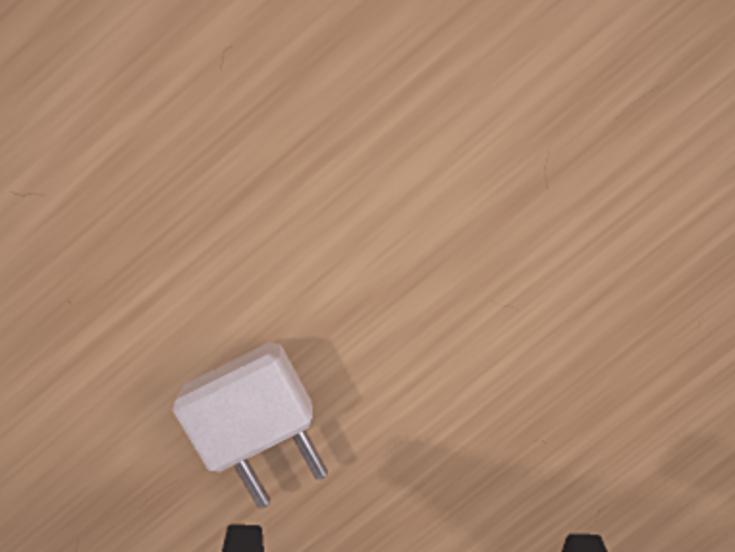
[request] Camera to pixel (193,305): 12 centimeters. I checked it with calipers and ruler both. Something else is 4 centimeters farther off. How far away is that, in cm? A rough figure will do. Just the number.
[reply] 16
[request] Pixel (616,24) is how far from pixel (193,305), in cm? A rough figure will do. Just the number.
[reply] 11
